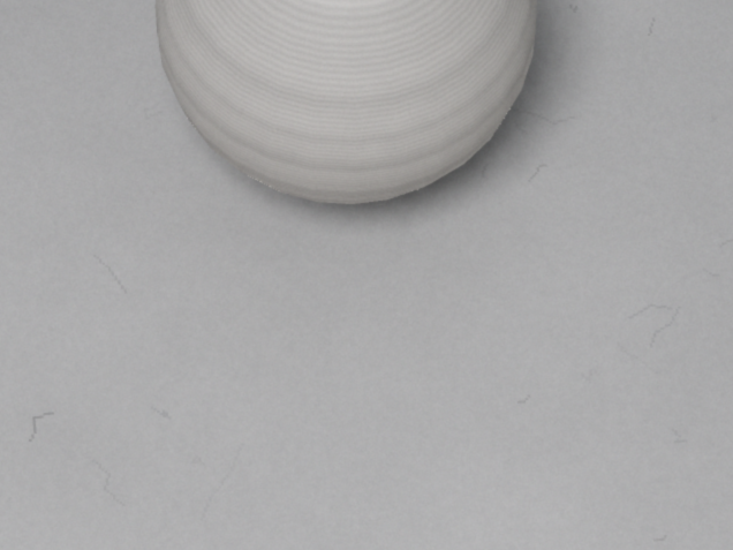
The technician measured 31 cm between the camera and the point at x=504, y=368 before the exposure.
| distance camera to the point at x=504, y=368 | 31 cm |
